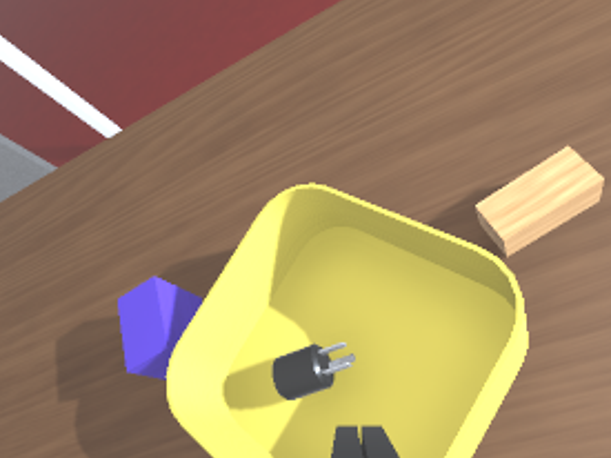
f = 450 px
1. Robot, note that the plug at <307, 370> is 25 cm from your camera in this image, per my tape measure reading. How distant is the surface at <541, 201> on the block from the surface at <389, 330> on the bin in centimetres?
approx. 10.8 cm
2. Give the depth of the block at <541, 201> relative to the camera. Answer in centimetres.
approx. 23.8 cm
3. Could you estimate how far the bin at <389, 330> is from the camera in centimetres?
approx. 26.6 cm
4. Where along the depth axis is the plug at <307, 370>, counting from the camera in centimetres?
25 cm
